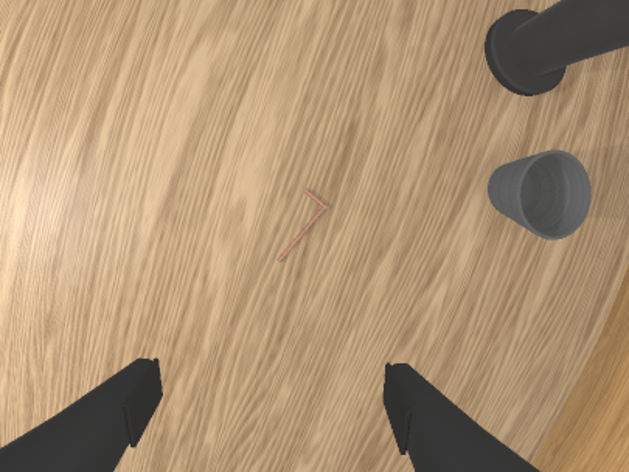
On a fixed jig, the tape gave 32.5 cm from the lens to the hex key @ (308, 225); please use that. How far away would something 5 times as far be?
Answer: 162.5 cm
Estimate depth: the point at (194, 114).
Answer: 31.4 cm
